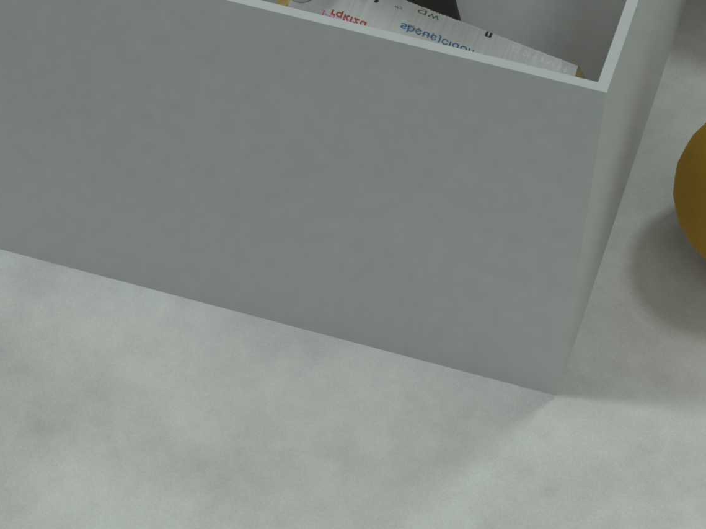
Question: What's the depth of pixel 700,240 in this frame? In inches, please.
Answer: 41.1 in.

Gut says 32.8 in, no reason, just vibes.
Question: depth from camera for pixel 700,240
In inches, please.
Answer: 41.1 in.

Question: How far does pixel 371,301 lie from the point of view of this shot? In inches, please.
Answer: 40 in.

